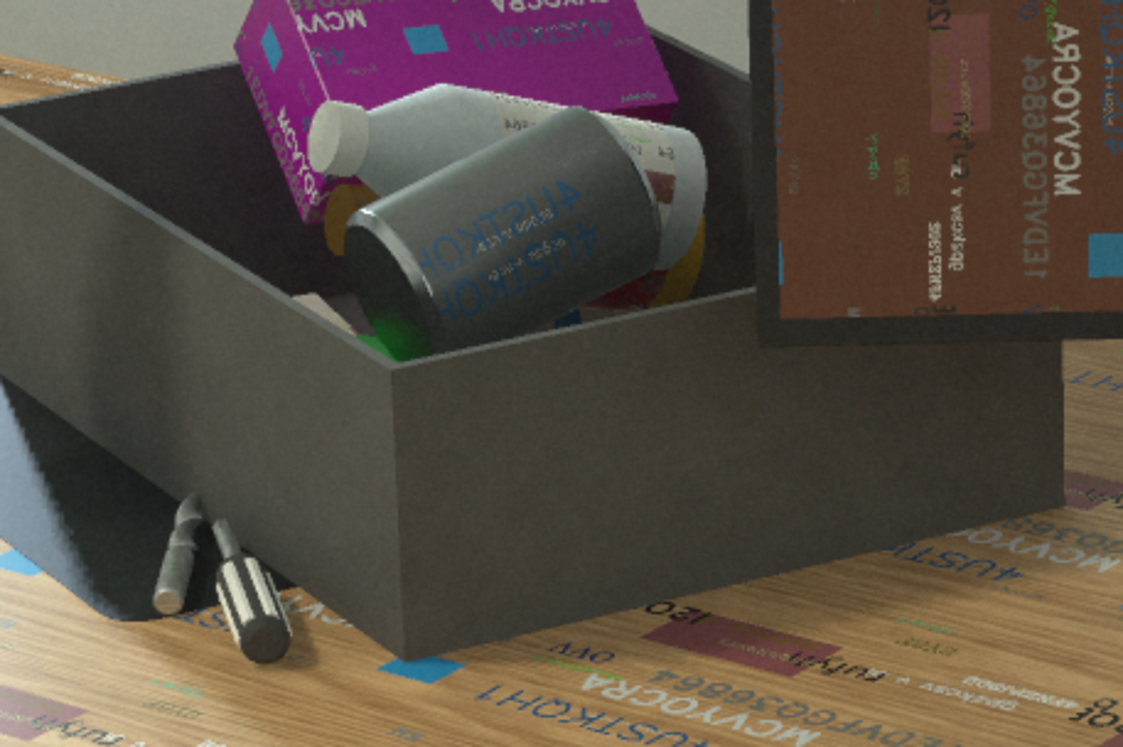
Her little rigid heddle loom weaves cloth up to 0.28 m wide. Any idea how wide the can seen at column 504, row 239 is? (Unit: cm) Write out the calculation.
Distance from the camera ~ 244.6 cm
Edge pixels: (464, 160), (544, 324)
Size in pixels = sqrt((544 - 464)**2 + (324 - 160)**2) = 182 px
Focal length ~ 6150 px
Real size = distance from the camera * size in pixels / focal length = 244.6 * 182 / 6150 = 7.2 cm
